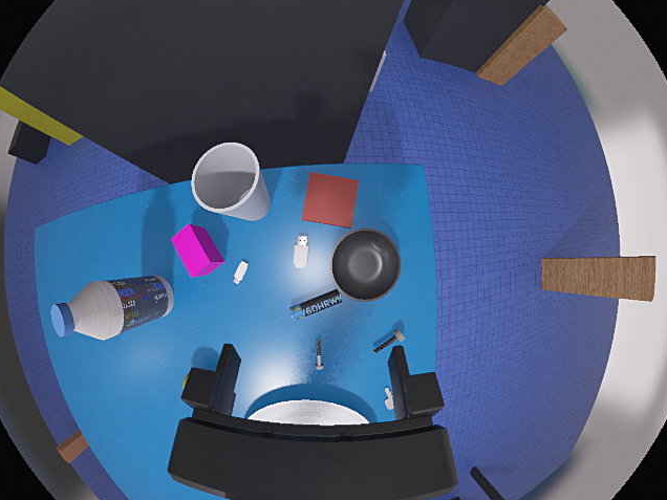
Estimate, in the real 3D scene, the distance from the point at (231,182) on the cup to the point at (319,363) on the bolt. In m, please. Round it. Approx. 0.25 meters
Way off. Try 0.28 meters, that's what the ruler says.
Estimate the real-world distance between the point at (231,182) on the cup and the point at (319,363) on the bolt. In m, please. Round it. 0.28 meters
